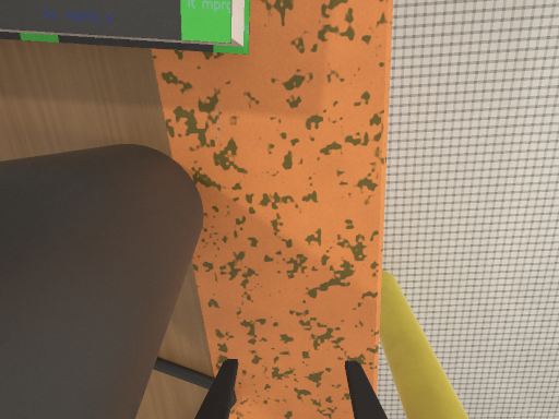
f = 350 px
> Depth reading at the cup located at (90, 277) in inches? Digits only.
2
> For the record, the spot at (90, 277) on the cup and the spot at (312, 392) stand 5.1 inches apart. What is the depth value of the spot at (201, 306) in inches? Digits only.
5.5
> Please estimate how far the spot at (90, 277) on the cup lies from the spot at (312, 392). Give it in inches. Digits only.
5.1
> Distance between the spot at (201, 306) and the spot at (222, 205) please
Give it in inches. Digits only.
1.7
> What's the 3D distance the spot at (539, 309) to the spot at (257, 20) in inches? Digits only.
45.9
